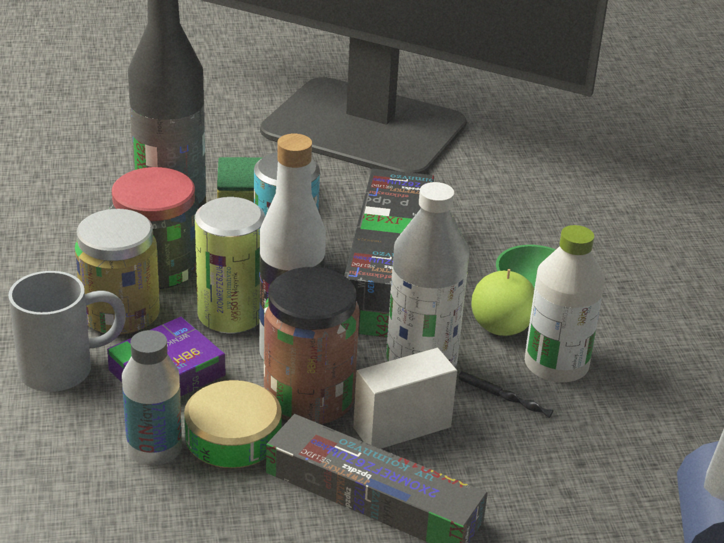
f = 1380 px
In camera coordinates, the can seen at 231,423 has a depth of 47in.
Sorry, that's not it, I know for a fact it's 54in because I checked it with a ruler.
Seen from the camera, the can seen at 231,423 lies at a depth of 54in.
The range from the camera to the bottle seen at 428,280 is 55in.
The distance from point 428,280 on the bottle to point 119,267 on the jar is 13in.
